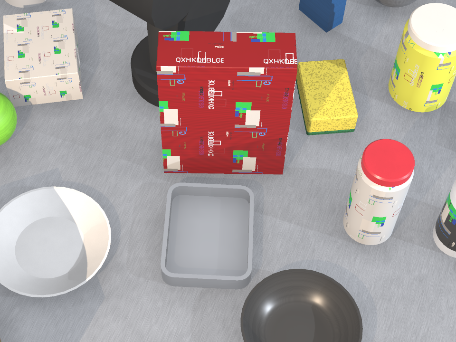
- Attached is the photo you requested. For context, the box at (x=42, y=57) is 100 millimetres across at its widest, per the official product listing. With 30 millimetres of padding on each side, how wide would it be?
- 160 millimetres
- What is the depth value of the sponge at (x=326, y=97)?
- about 1134 millimetres
